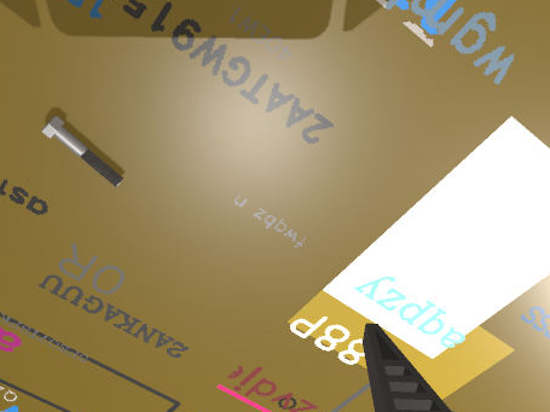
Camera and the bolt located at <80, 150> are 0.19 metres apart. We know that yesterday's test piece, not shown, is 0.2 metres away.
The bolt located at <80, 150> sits 0.19 metres from the camera.
